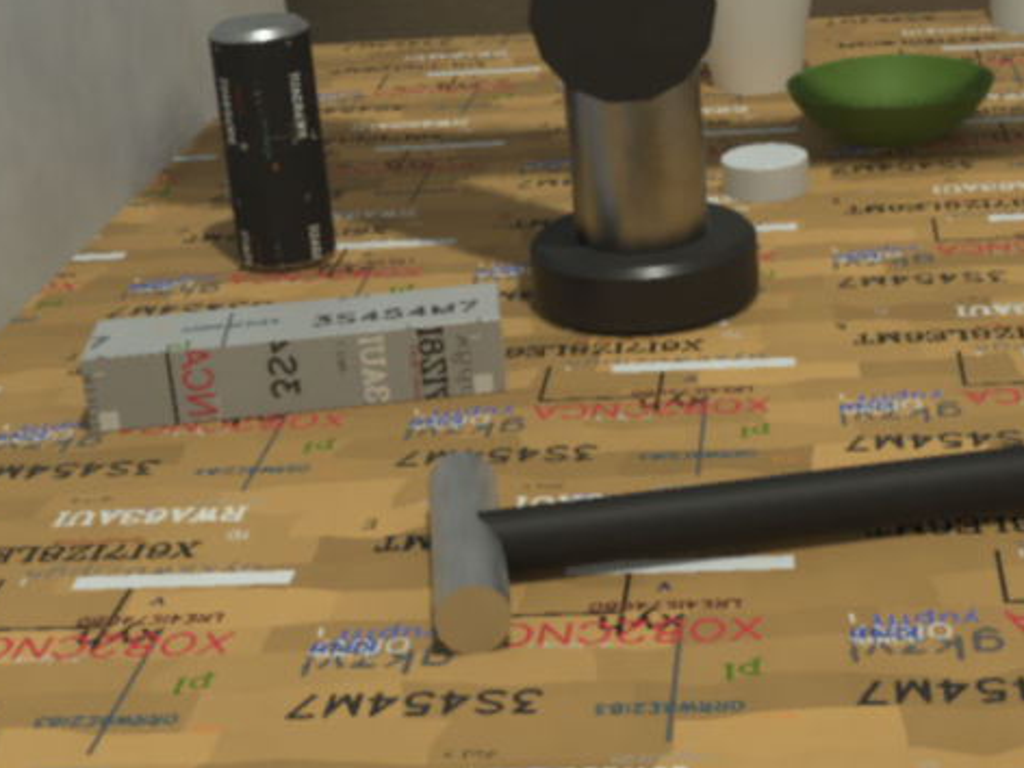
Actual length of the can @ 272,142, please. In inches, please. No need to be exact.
5 inches.
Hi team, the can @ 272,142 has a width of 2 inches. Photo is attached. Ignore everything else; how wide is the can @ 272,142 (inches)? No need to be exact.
2 inches.
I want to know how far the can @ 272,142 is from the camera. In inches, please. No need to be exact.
42 inches.
